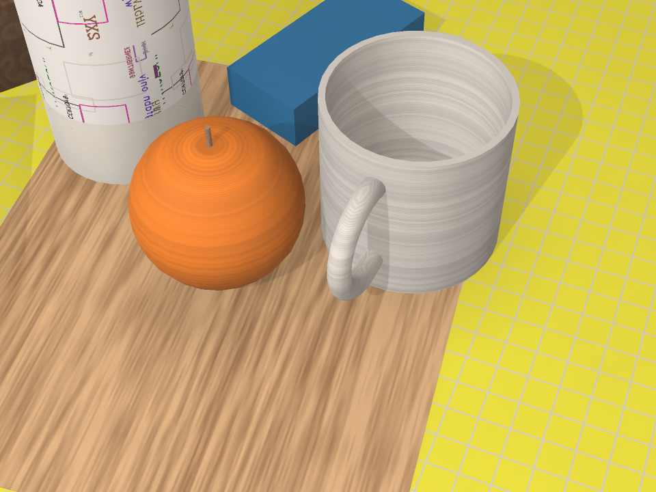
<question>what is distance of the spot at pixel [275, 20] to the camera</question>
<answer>~0.604 meters</answer>
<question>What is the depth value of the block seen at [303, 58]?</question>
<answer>~0.543 meters</answer>
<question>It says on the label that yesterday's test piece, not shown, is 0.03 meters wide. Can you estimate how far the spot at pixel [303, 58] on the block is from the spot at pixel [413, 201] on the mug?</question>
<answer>~0.144 meters</answer>
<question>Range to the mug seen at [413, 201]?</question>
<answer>~0.431 meters</answer>
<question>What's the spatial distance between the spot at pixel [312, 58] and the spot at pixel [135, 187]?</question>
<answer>~0.14 meters</answer>
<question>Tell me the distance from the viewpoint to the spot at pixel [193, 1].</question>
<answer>~0.616 meters</answer>
